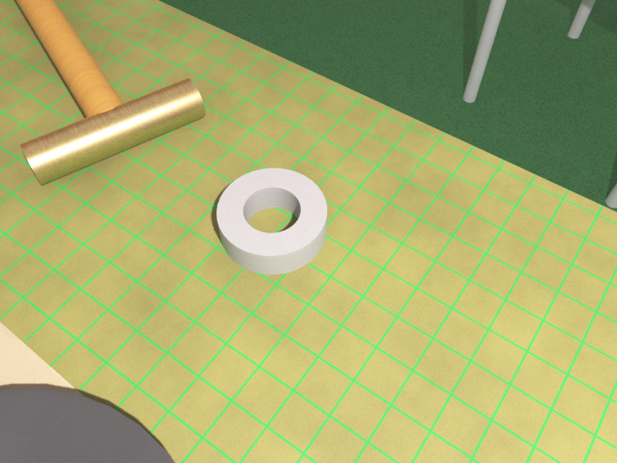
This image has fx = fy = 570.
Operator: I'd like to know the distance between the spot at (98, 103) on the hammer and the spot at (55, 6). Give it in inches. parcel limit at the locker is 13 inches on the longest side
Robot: 4.8
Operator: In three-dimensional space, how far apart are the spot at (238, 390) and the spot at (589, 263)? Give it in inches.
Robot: 8
